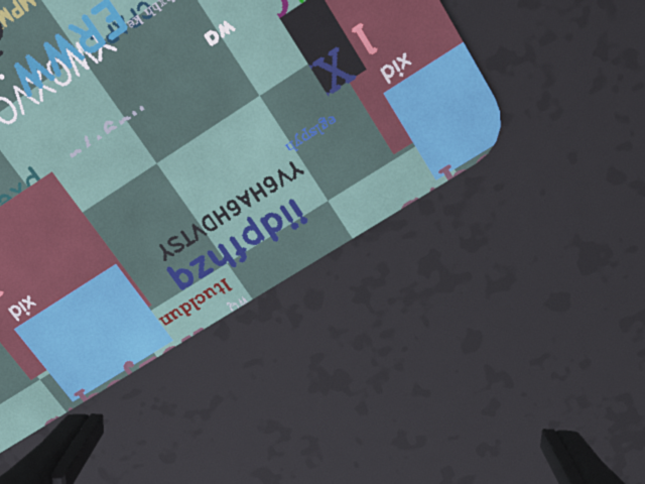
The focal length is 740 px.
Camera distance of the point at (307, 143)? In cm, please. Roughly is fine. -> 26 cm
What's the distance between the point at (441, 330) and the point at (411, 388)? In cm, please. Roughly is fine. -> 3 cm
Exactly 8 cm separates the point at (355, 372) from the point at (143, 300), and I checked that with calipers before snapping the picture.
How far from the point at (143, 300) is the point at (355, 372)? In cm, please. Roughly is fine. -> 8 cm
